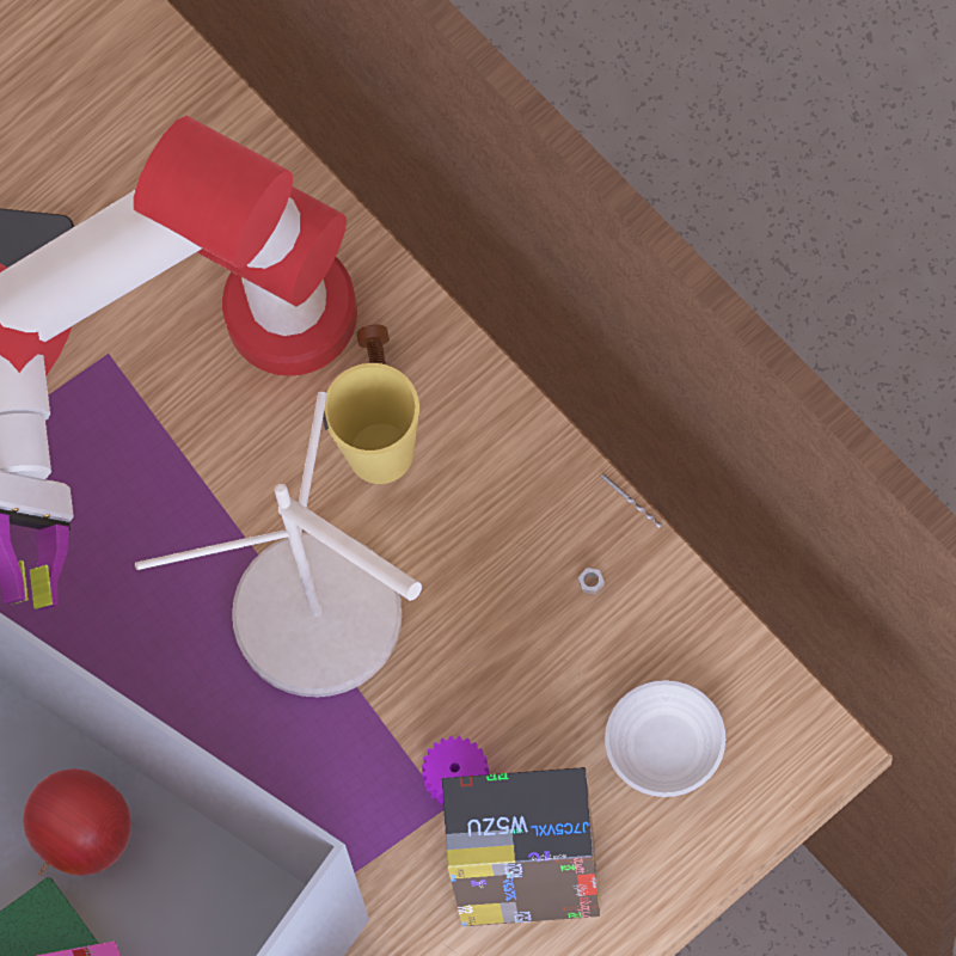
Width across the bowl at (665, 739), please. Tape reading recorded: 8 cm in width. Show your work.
Physical span = 8.0 cm (as stated)
Answer: 8.0 cm
